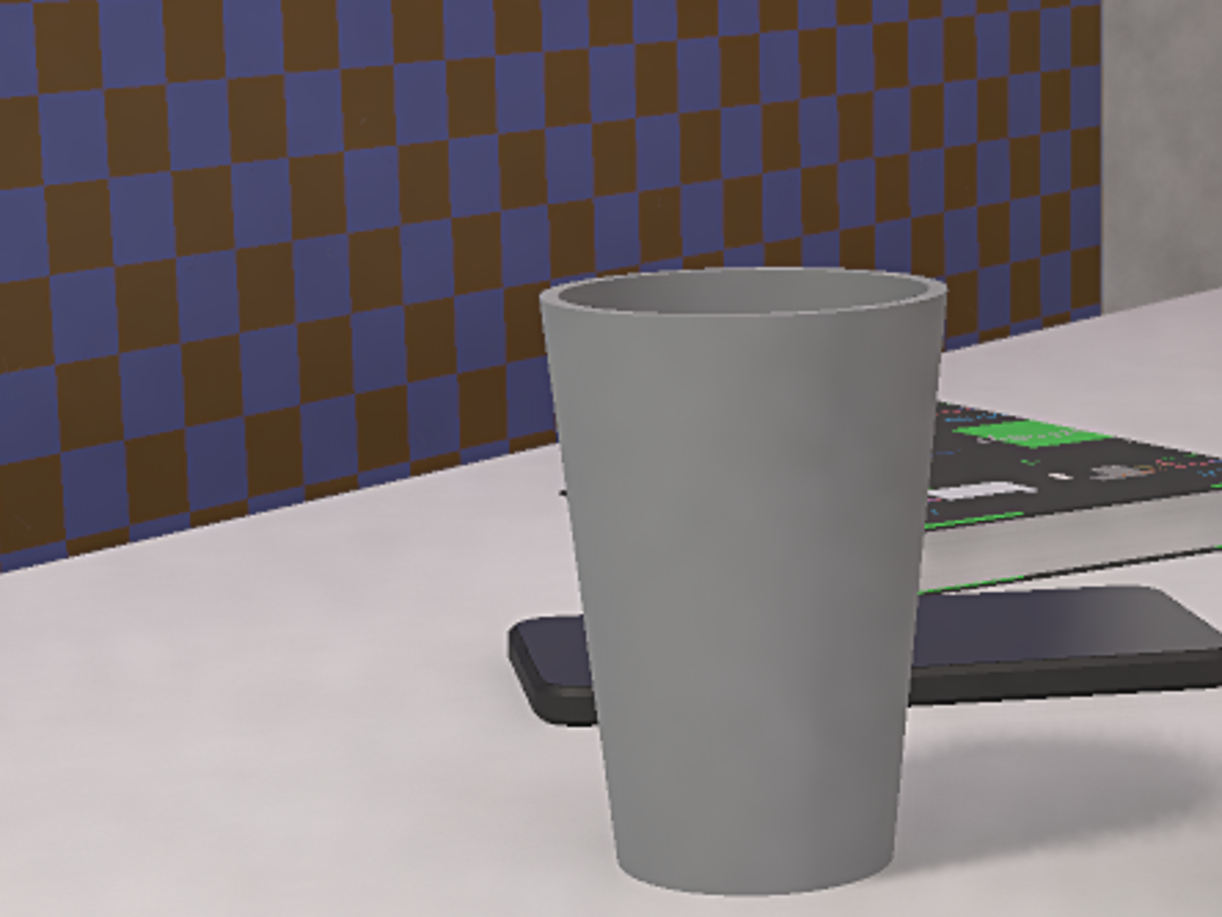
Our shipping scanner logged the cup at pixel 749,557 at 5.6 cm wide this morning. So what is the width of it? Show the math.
Physical size = 5.6 cm (as stated)
So the width is 5.6 cm.
